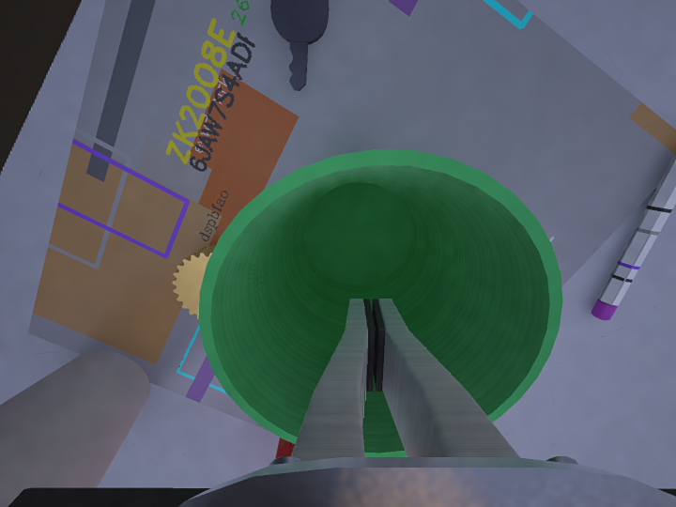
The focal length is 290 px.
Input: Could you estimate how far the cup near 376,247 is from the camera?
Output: Approximately 0.157 m
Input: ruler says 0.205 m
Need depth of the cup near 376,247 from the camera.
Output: 0.205 m
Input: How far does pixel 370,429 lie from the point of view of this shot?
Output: Approximately 0.123 m
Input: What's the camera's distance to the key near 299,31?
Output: Approximately 0.161 m
